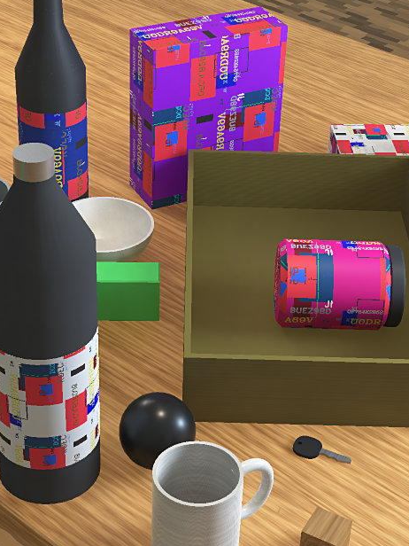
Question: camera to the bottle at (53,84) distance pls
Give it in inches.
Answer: 47.9 in

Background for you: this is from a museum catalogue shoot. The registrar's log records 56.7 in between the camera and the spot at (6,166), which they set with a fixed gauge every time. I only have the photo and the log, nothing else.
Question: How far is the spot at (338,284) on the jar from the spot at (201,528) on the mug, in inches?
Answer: 13.2 in

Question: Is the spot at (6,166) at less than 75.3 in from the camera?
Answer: Yes

